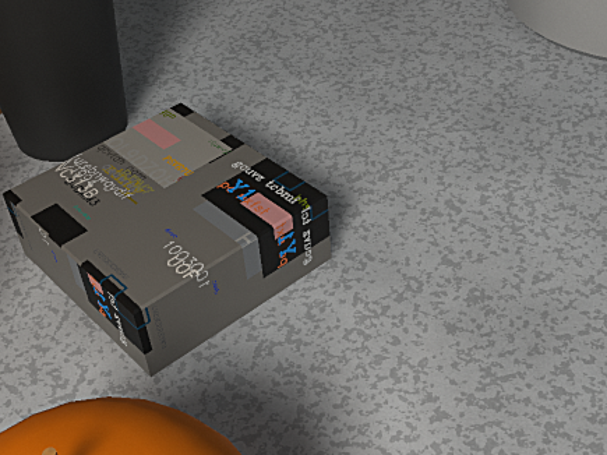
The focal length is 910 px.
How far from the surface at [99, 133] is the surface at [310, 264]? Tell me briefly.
roughly 116 mm
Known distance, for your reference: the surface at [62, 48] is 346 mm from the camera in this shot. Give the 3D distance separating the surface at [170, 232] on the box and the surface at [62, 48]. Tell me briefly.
Straight line: 99 mm.
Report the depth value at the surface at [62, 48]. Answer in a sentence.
The depth is 346 mm.
